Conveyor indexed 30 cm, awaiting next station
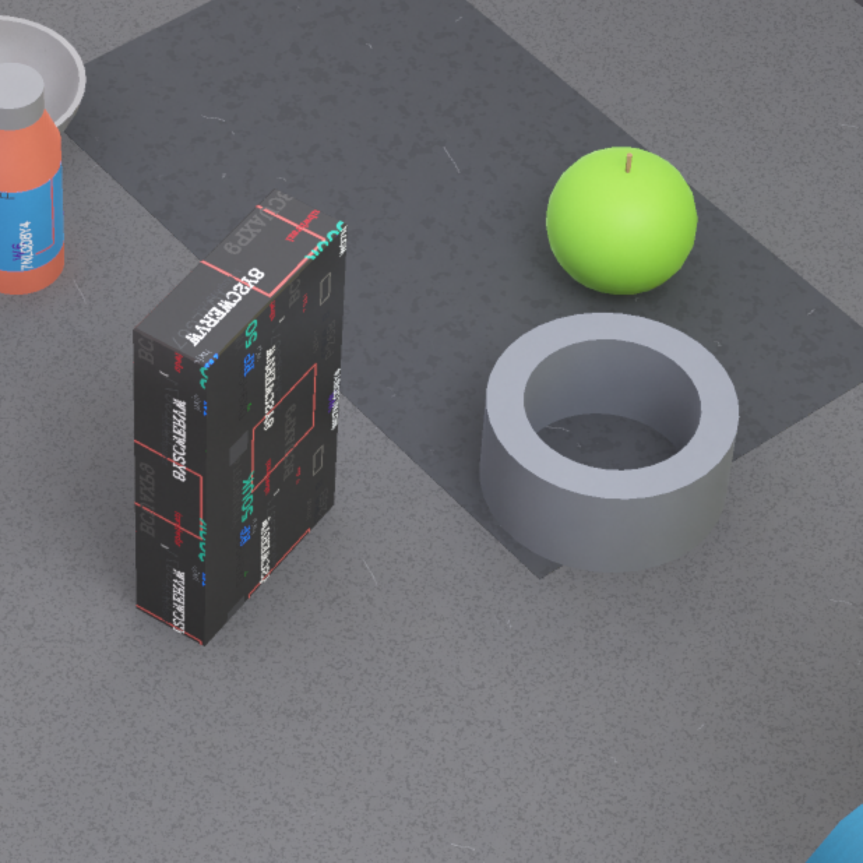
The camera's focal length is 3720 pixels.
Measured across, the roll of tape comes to 11 cm.
